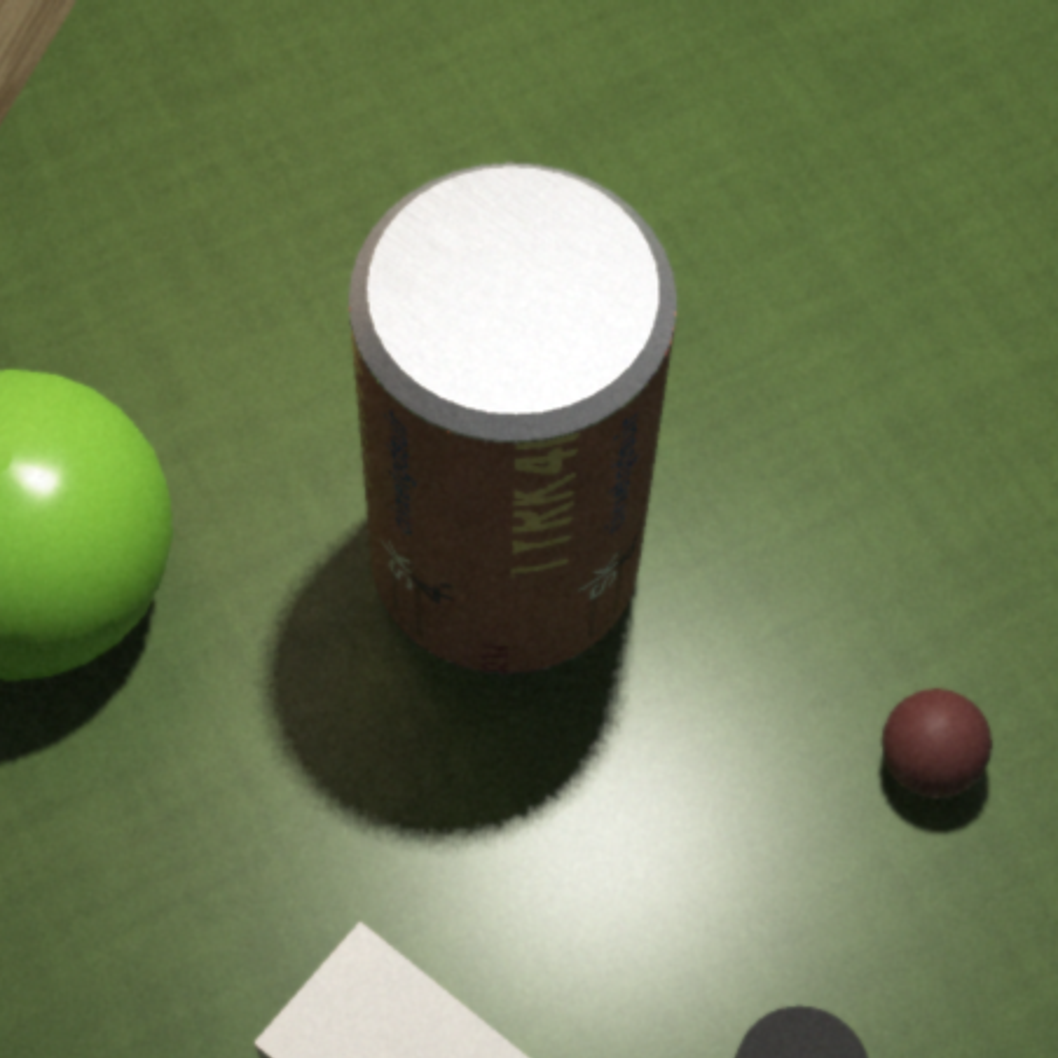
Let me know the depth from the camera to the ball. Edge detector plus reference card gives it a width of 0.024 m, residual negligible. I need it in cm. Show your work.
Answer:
Real size ~ 2.4 cm (as stated)
Opposite edges: (883, 743), (991, 743)
Size in pixels = 991 - 883 = 108 px
Focal length ~ 2330 px
Distance = focal length * real size / size in pixels = 2330 * 2.4 / 108 = 51.8 cm
